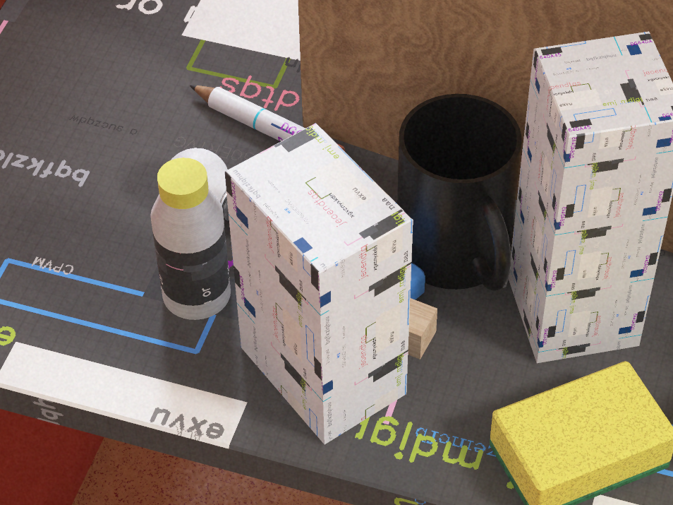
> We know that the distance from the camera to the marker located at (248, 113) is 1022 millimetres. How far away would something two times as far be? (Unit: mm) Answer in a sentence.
That would be 2044 millimetres.
